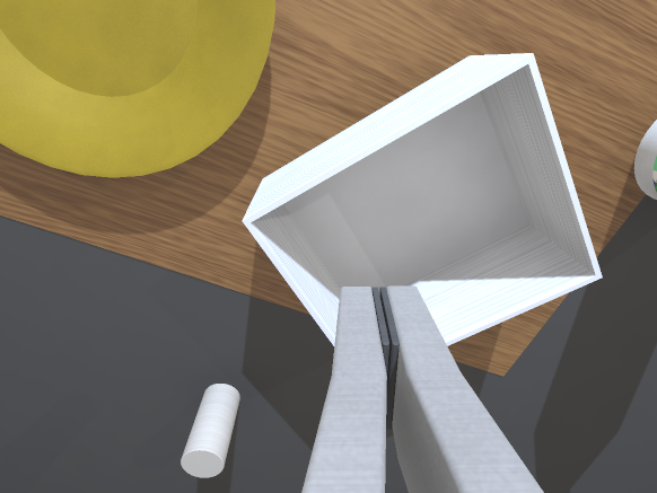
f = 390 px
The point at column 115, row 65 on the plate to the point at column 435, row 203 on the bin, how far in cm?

19.5

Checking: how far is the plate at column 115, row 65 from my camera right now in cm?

20.5

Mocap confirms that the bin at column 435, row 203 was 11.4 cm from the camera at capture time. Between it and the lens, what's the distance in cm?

11.4

